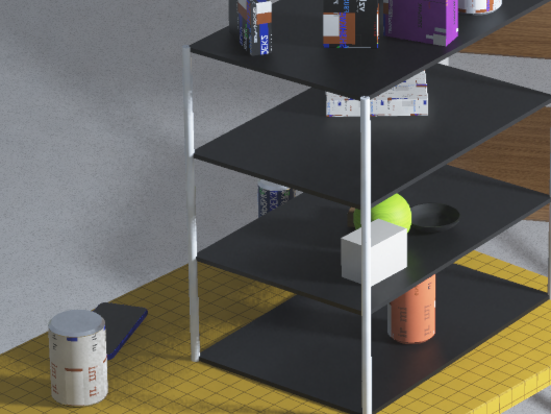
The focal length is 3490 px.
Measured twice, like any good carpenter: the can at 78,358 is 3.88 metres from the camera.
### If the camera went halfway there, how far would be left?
1.94 metres

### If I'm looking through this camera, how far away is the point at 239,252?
3.96 metres

